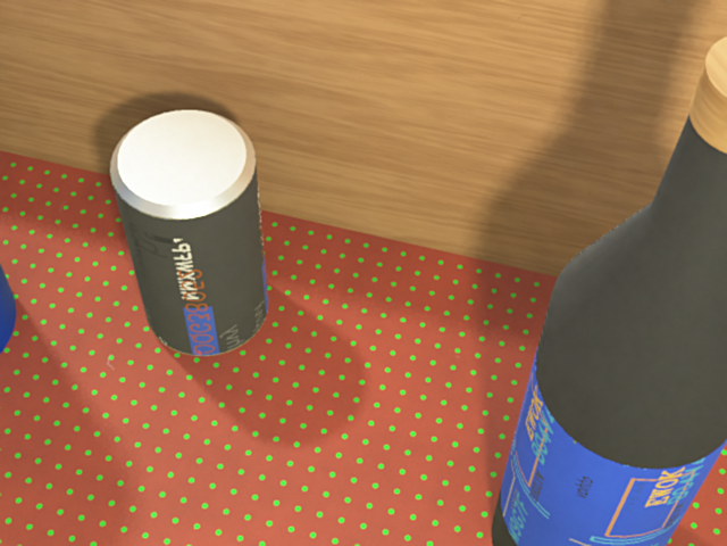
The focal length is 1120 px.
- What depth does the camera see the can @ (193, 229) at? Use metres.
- The depth of the can @ (193, 229) is 0.498 m.
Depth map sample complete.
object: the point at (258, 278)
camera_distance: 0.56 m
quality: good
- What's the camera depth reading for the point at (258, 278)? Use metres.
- The z-distance from the camera to the point at (258, 278) is 0.56 m.
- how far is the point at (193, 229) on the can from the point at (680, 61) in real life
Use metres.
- From the point at (193, 229) on the can to the point at (680, 61) it is 0.224 m.
